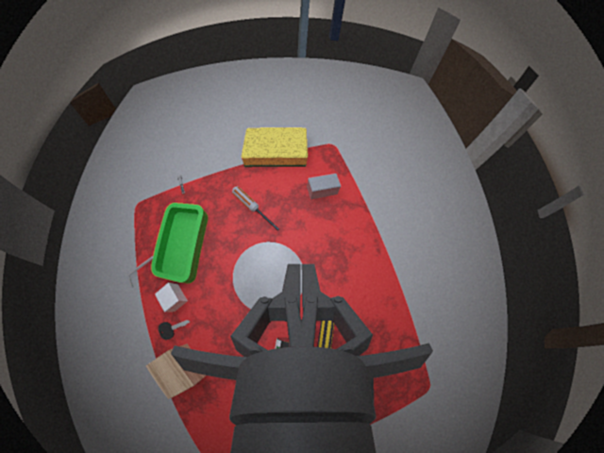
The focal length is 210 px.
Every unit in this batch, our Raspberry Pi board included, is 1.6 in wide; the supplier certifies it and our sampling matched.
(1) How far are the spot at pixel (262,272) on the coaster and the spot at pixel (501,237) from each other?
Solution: They're about 78.9 in apart.
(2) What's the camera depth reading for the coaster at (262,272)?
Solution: Somewhere near 11.1 in.
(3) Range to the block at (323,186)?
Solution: The camera is 12 in from the block at (323,186).
